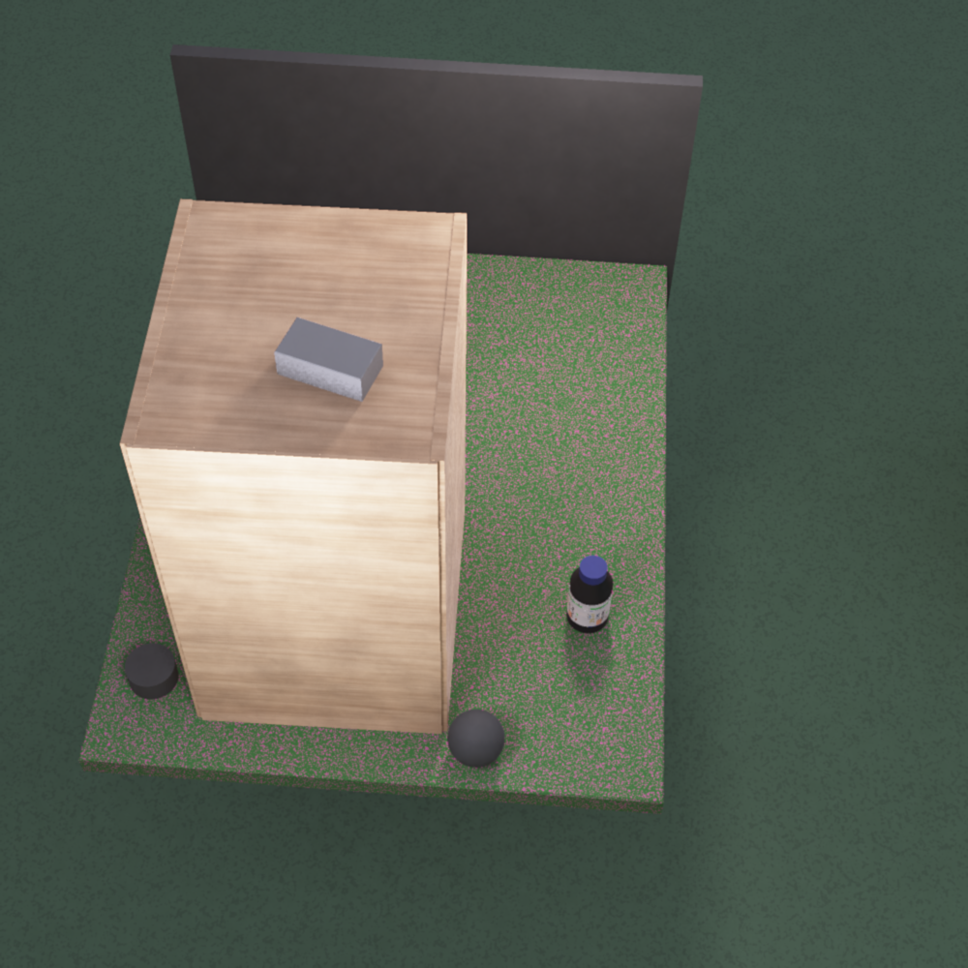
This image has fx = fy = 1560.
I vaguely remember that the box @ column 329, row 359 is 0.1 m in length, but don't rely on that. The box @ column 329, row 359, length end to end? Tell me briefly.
Probably 0.09 m.
